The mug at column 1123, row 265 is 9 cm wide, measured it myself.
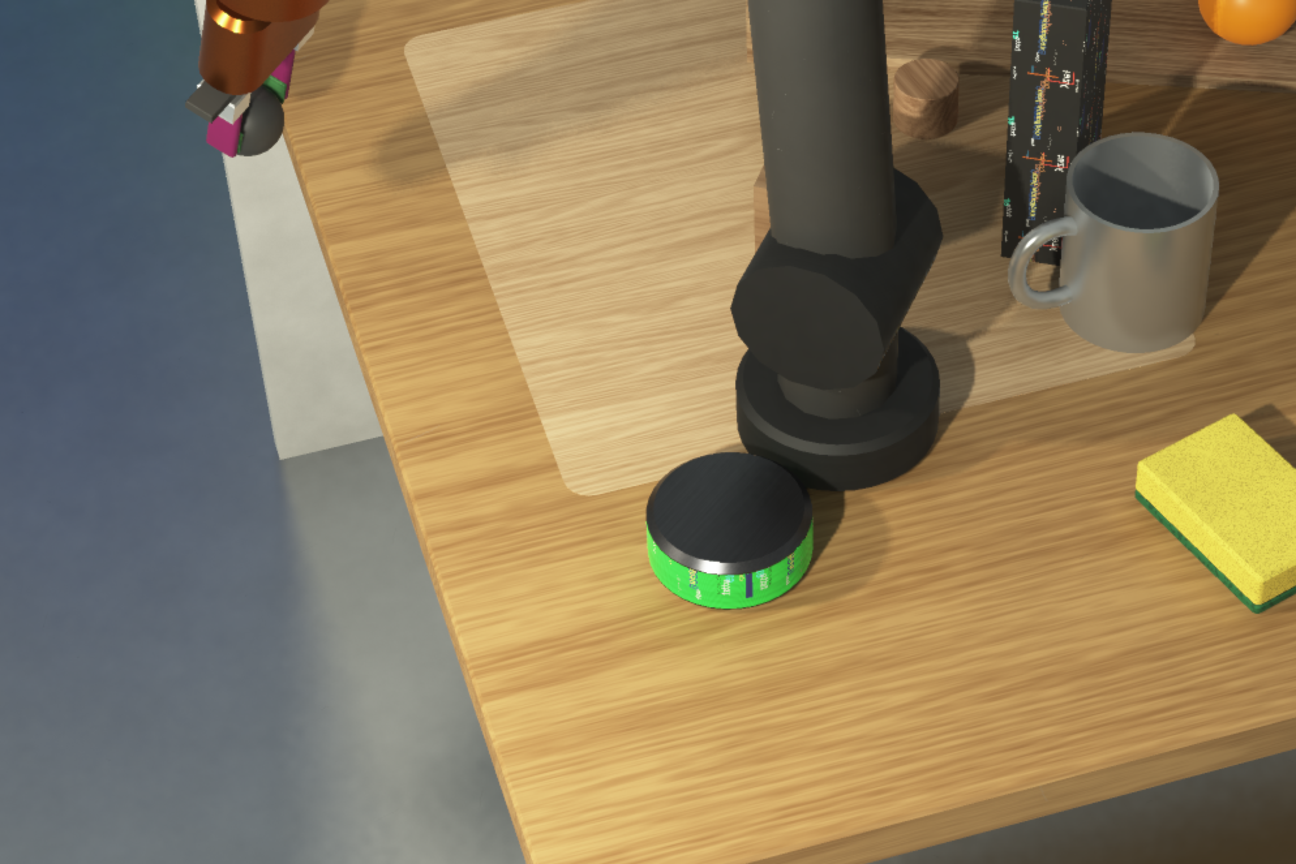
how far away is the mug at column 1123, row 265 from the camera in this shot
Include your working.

True span = 9.0 cm (from the question)
Endpoints: (1066, 201), (1207, 282)
Span in pixels = √((1207 − 1066)² + (282 − 201)²) = 163 px
Focal length ≈ 3240 px
Distance = focal length × true span / span in pixels = 3240 × 9.0 / 163 = 178.9 cm
